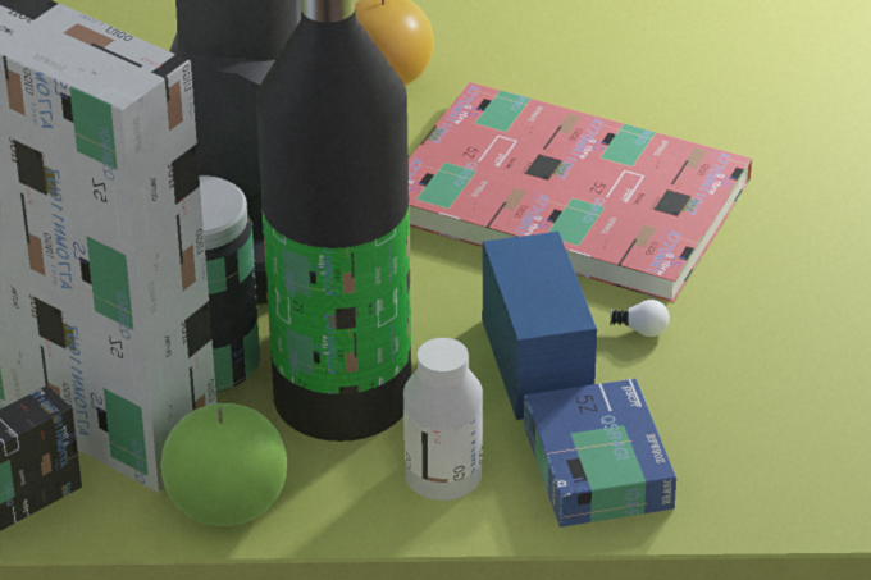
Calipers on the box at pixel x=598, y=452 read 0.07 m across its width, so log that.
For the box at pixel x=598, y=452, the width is 0.07 m.
